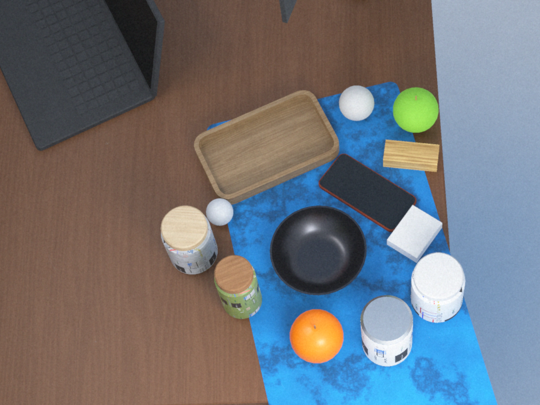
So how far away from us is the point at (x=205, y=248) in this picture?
approximately 1.81 meters
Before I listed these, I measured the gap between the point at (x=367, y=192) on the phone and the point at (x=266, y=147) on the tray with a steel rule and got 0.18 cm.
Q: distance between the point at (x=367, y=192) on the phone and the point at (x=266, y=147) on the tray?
That 0.18 cm doesn't fit this picture. I'd estimate 0.18 meters.
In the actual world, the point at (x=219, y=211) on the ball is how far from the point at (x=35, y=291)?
approximately 0.31 meters
